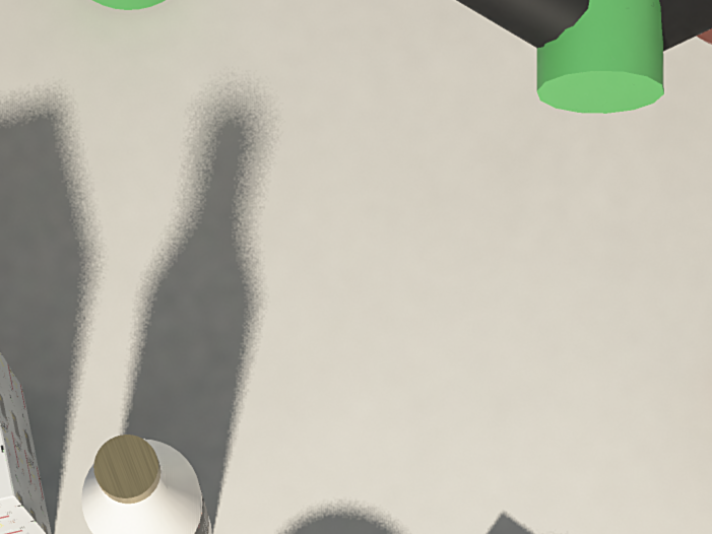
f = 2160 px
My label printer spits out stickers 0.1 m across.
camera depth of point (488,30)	1.305 m.
